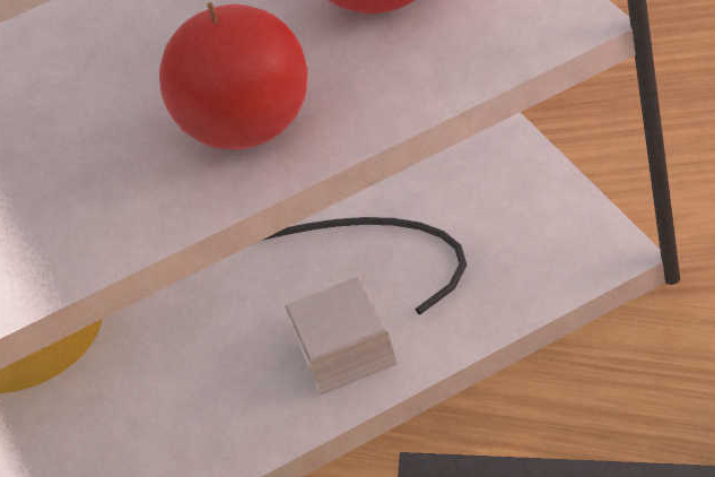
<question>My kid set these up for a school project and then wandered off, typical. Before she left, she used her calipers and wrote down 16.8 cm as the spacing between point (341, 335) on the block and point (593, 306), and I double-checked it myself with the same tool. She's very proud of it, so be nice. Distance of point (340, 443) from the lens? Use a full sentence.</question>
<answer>The distance from the camera to point (340, 443) is 106.5 cm.</answer>
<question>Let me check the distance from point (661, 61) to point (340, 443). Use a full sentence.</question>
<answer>As the crow flies, point (661, 61) to point (340, 443) is 42.6 cm.</answer>
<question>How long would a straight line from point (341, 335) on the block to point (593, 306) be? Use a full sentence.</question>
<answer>A string stretched from point (341, 335) on the block to point (593, 306) would measure 16.8 cm.</answer>
